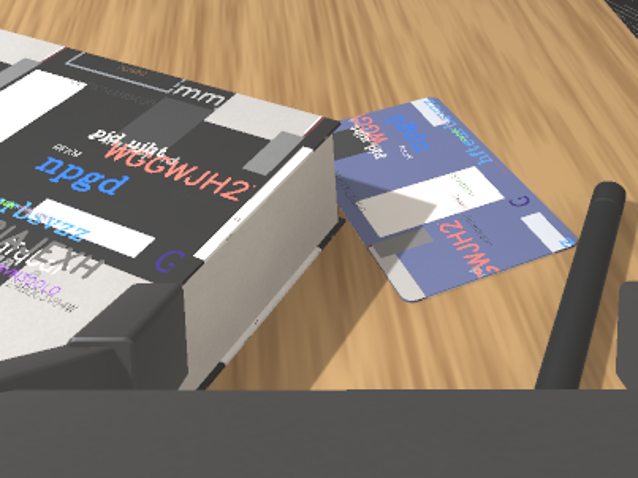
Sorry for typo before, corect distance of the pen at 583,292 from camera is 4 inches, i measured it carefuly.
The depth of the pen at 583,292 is 4 inches.
